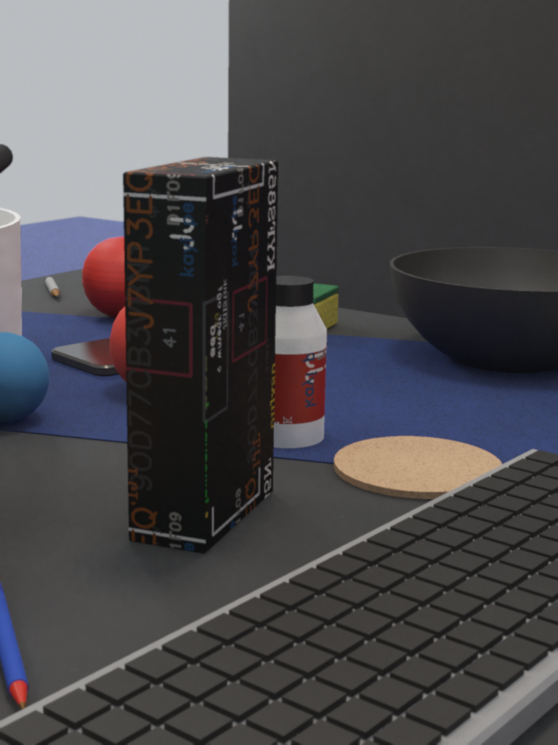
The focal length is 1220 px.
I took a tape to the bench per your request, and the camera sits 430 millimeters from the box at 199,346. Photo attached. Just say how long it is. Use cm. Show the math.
Distance from the camera ≈ 43.0 cm (given)
Endpoints: (200, 157), (200, 552)
Apparent size = 552 - 157 = 395 px
True size = distance from the camera * apparent size / focal length = 43.0 * 395 / 1220 = 13.9 cm
